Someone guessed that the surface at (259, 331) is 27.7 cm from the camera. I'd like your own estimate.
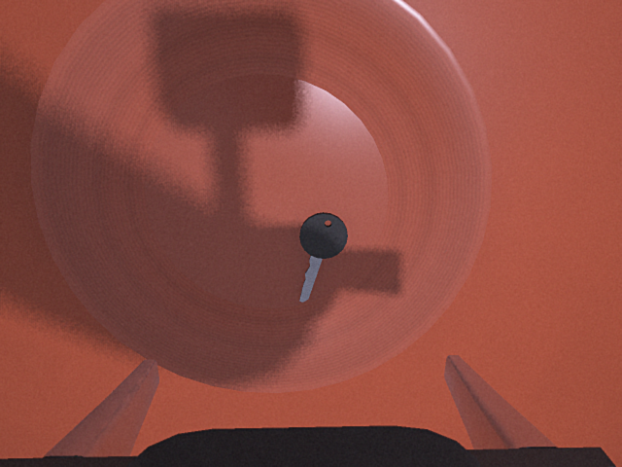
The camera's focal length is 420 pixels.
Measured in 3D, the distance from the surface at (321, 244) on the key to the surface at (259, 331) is 6.8 cm.
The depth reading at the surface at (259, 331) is 26.1 cm.
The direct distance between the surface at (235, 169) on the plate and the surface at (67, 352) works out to 16.9 cm.
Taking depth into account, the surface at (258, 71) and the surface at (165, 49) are 4.4 cm apart.
